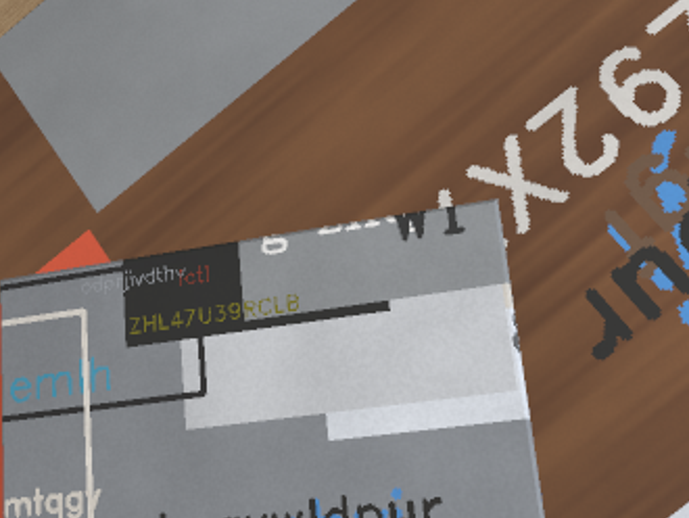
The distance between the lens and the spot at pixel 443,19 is 220 mm.
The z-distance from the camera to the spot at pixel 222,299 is 164 mm.
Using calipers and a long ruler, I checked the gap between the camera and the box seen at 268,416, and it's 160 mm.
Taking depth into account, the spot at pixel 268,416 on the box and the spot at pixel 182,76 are 118 mm apart.
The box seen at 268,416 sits 160 mm from the camera.
